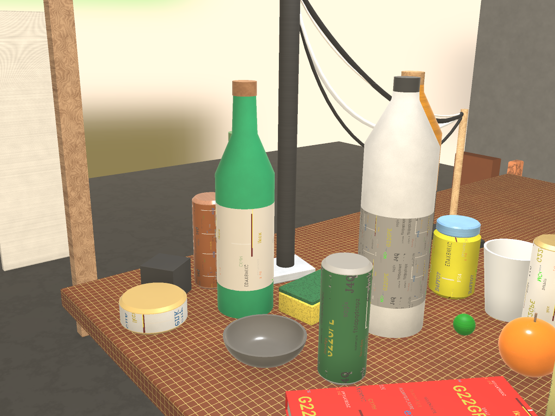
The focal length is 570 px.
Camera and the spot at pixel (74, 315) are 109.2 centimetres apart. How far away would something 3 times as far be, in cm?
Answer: 327.6 centimetres.
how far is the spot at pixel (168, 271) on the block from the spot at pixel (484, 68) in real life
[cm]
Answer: Roughly 472.3 centimetres.
